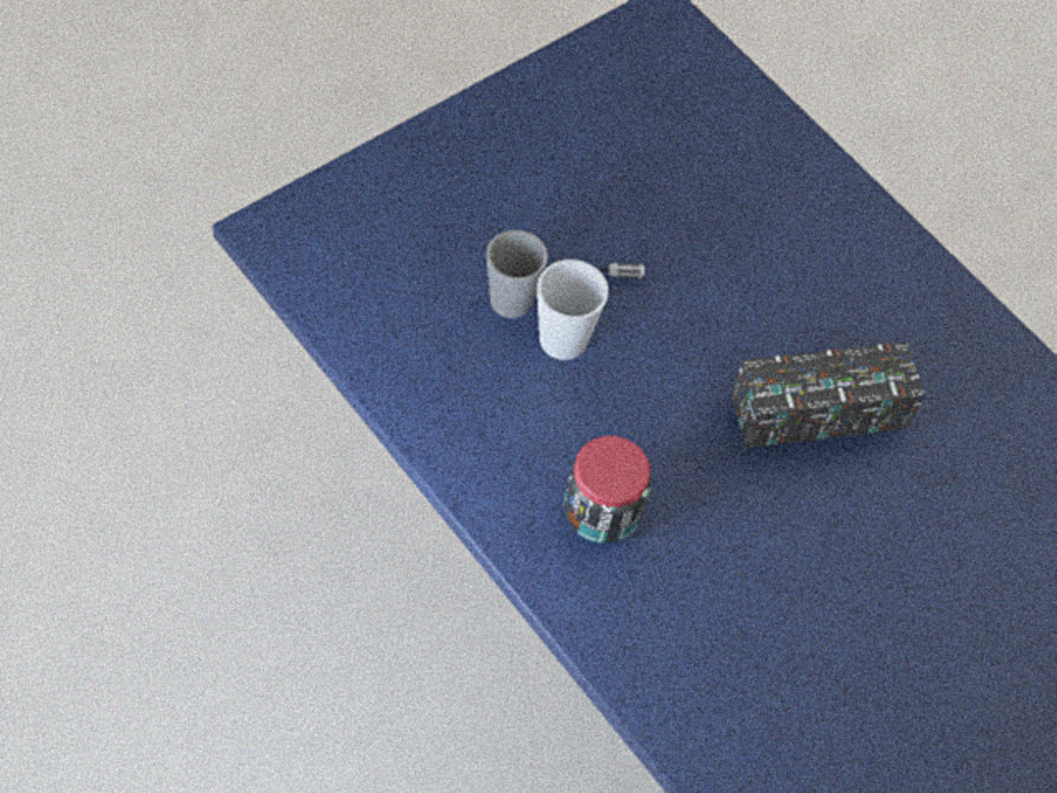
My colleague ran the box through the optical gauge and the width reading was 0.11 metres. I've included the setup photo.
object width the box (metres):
0.11
